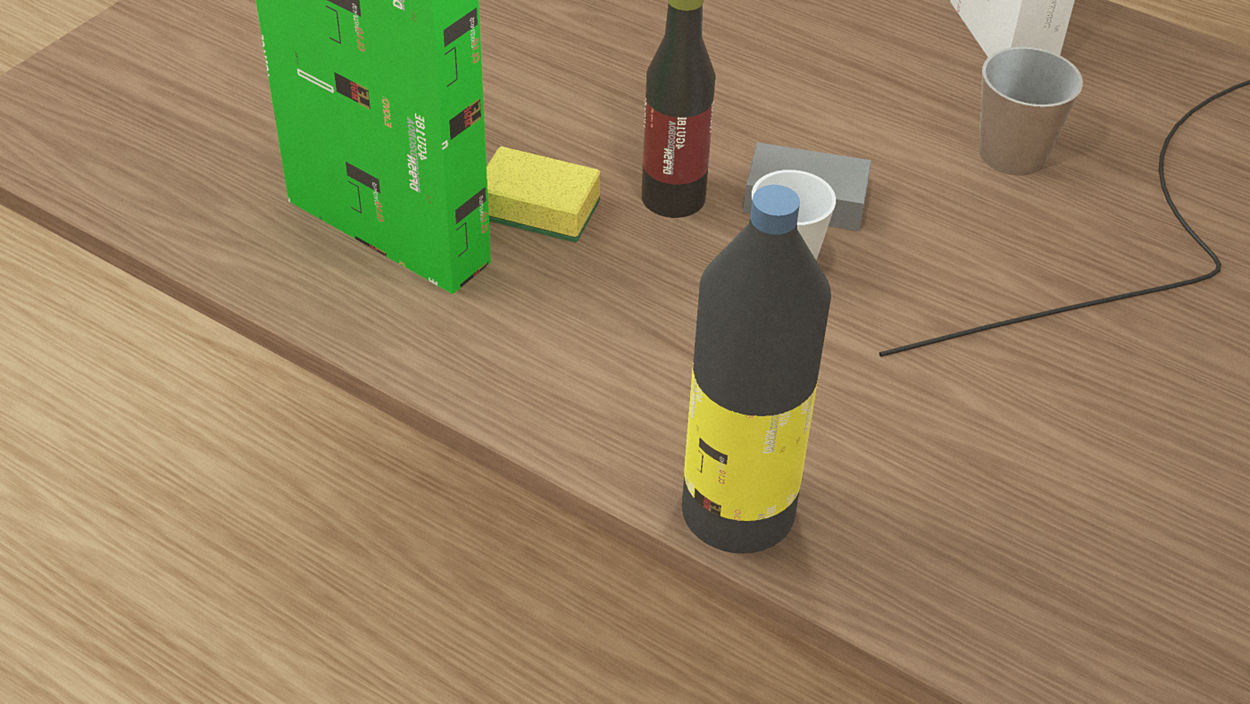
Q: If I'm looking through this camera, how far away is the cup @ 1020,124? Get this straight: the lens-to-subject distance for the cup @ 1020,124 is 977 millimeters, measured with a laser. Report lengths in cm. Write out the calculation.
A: Distance from the camera = 97.7 cm, as given
There's nothing to calculate: the depth is 97.7 cm.
